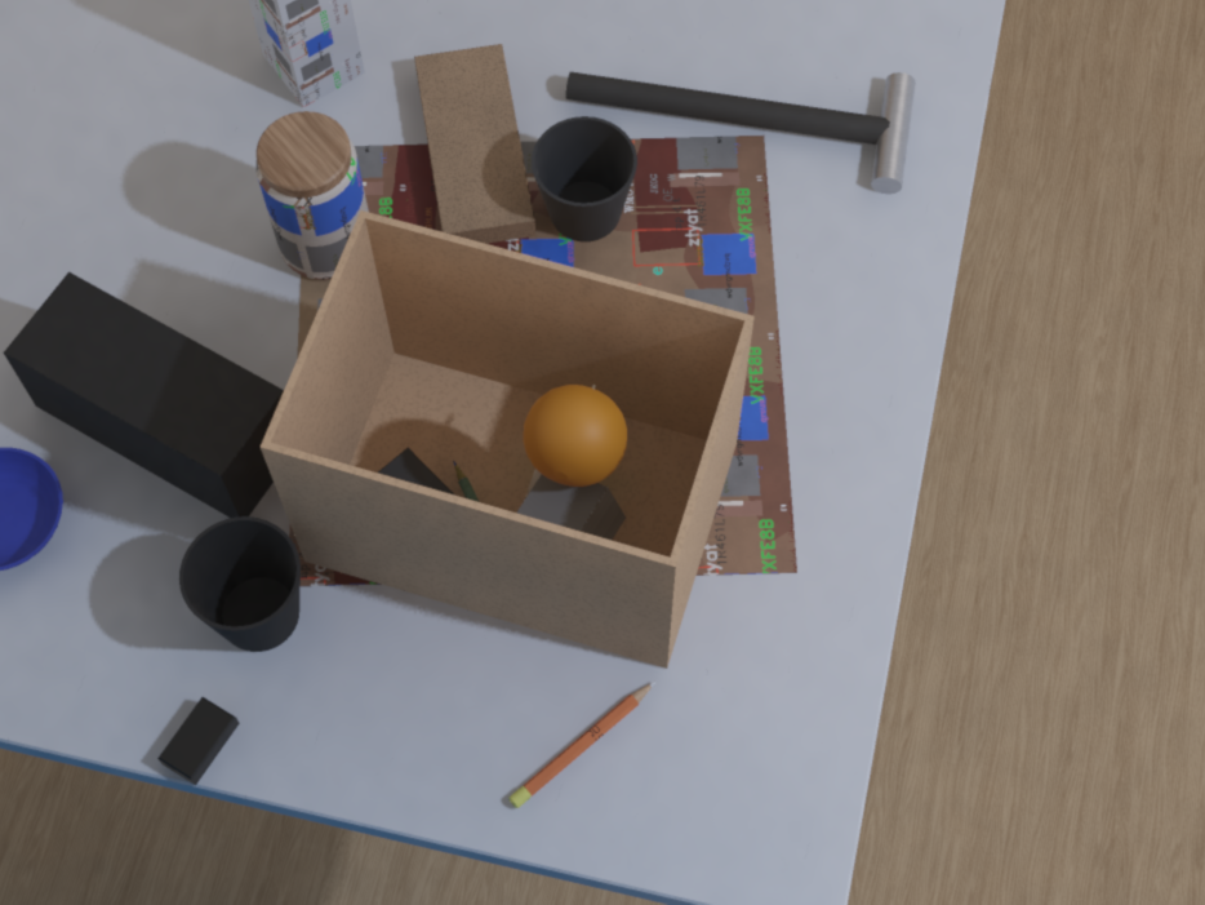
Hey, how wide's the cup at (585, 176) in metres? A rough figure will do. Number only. 0.1
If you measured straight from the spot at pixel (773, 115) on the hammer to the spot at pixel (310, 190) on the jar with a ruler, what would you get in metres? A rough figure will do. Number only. 0.4
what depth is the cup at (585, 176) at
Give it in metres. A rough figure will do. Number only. 1.7
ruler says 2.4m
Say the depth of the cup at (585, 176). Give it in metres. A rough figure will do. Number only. 2.4
